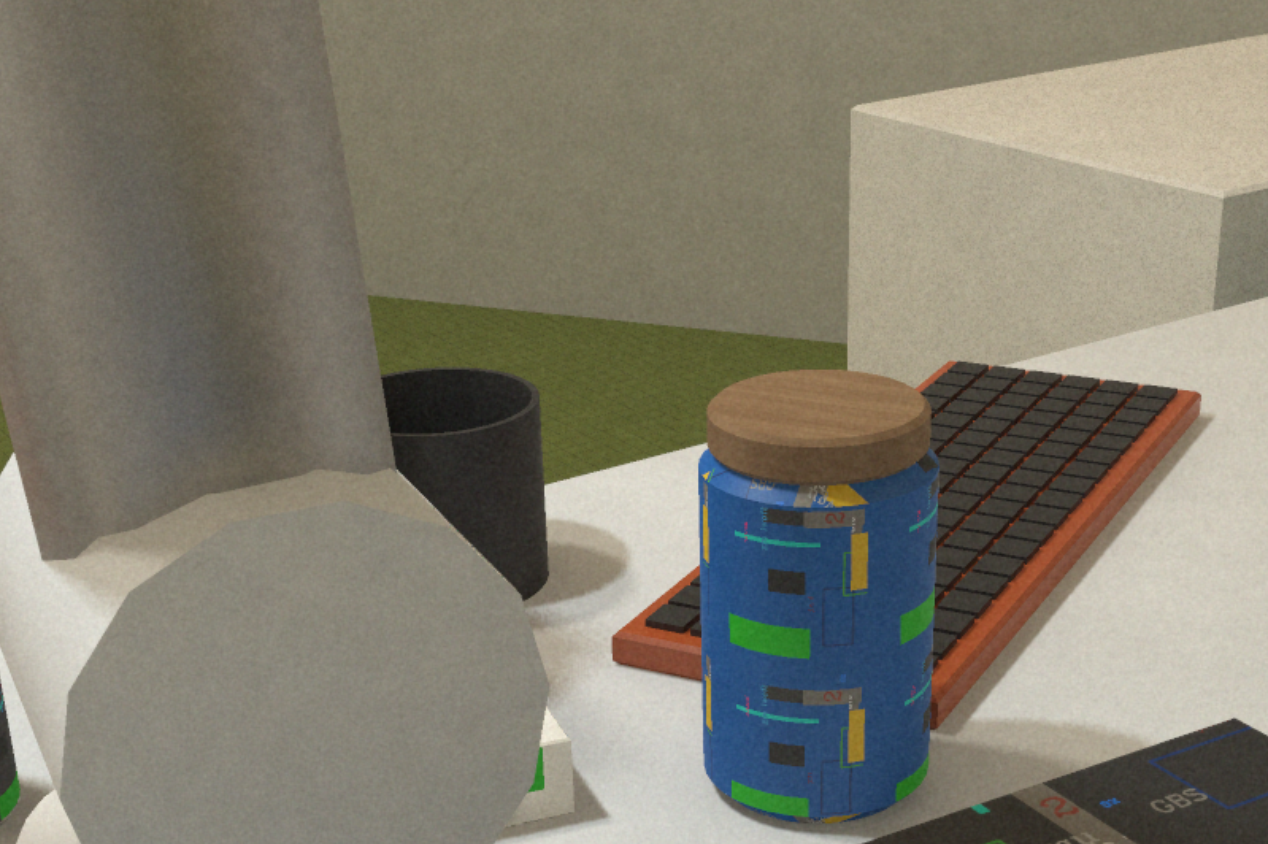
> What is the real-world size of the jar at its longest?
145 millimeters
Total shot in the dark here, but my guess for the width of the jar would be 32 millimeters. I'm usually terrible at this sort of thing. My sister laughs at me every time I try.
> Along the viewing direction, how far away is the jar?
631 millimeters
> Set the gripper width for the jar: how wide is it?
73 millimeters
